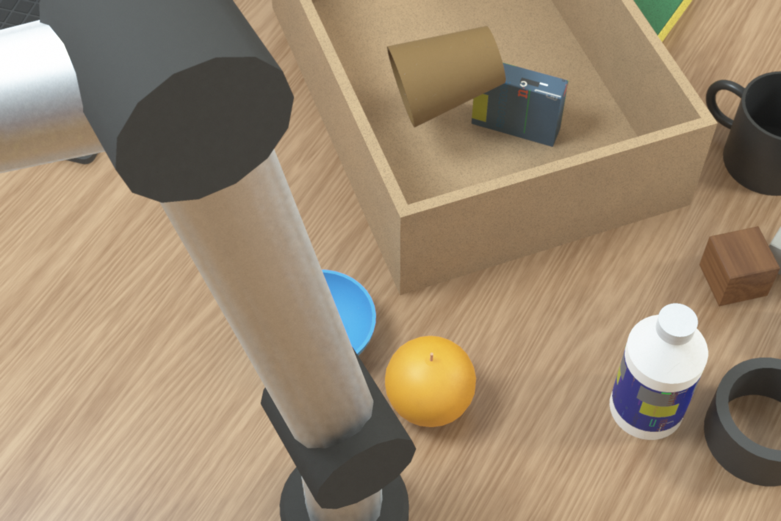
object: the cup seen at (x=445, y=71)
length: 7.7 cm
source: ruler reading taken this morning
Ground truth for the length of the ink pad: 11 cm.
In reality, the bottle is 4.8 cm wide.
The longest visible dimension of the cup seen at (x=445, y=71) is 7.7 cm.
